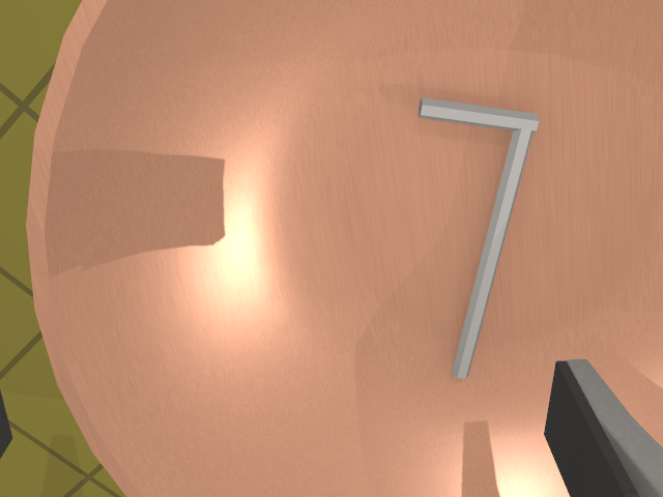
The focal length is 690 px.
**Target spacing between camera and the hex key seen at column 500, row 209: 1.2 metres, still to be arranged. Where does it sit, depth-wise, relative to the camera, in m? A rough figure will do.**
Approximately 0.16 metres.

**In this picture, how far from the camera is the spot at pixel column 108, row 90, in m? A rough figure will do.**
Approximately 0.12 metres.

